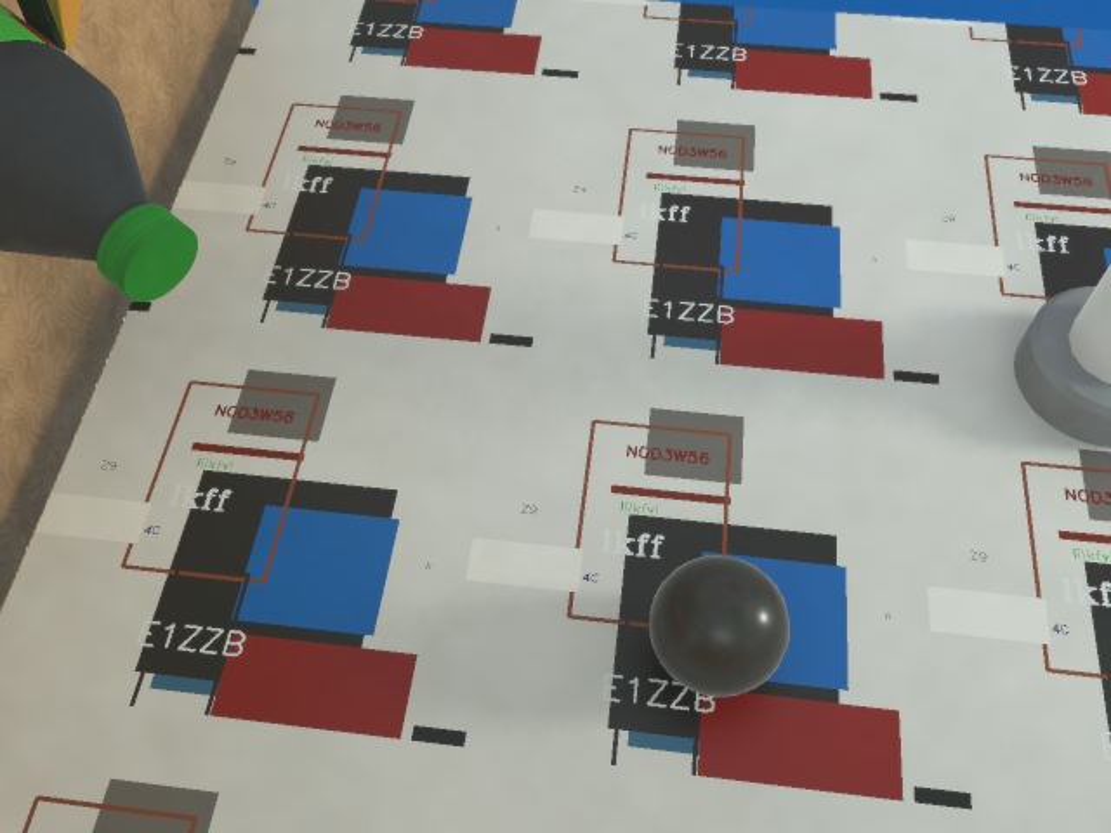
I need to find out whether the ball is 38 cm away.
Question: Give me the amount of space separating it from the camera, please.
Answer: 48.5 cm

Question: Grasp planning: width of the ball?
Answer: 6.3 cm

